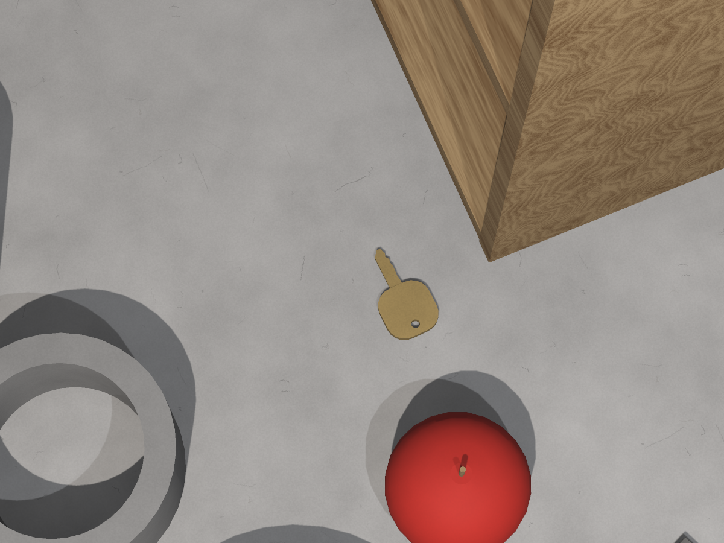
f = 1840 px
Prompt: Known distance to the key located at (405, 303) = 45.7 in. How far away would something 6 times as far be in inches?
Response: 274.2 in

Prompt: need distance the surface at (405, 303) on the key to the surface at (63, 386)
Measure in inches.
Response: 8.7 in

